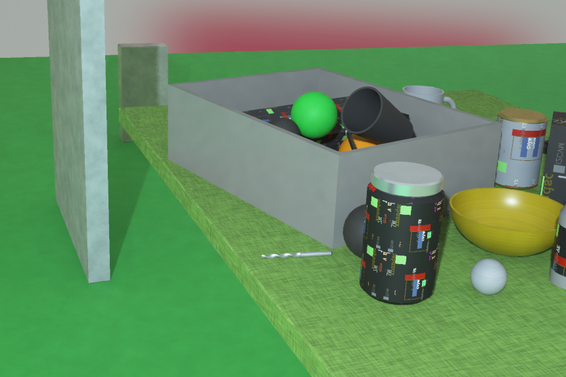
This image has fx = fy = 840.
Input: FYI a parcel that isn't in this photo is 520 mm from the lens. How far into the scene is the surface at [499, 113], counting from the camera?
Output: Approximately 1252 mm.
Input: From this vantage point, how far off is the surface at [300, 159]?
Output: Approximately 1043 mm.
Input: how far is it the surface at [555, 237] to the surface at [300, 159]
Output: Approximately 320 mm.
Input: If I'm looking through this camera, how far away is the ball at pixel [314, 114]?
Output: Approximately 1154 mm.
